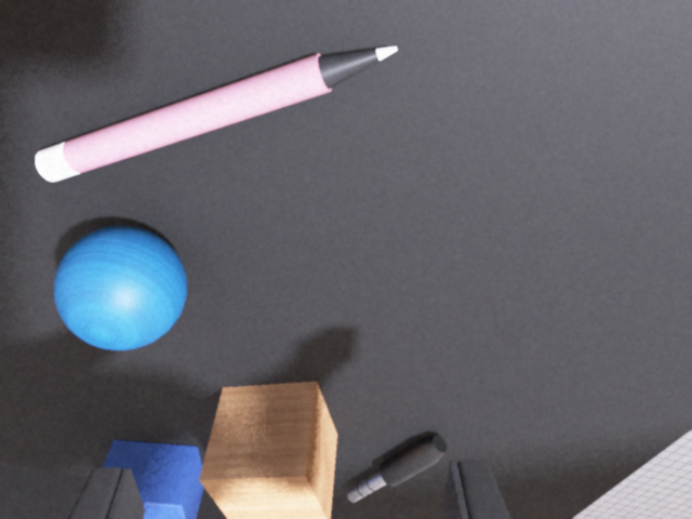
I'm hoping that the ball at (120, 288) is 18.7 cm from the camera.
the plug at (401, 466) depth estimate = 24.7 cm
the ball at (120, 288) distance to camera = 15.2 cm
